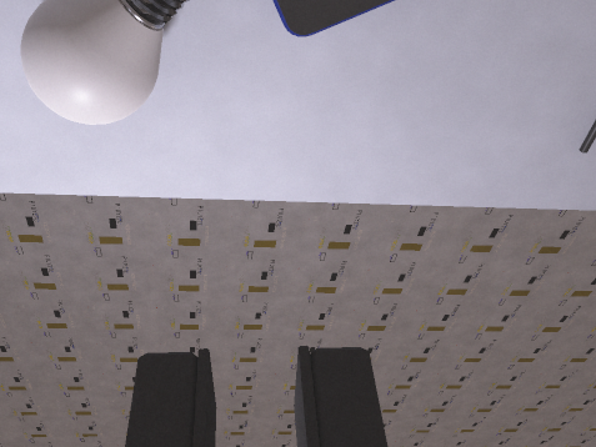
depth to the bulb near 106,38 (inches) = 8.4
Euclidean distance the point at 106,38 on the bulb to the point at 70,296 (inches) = 62.8
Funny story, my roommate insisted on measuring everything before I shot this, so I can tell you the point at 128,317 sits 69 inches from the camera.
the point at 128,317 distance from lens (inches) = 69
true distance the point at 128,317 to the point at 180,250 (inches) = 14.9
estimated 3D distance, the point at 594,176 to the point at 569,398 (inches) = 95.9
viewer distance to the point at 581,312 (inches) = 77.5
